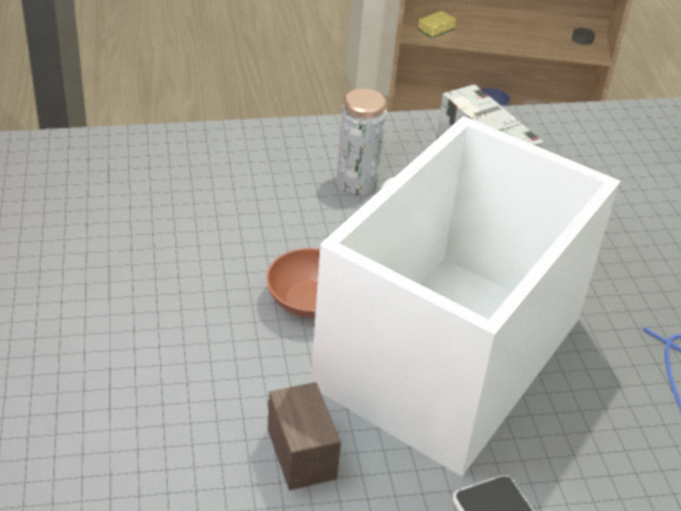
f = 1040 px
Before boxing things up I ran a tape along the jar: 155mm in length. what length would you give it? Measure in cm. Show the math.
Actual size ≈ 15.5 cm (given)
So the length is 15.5 cm.
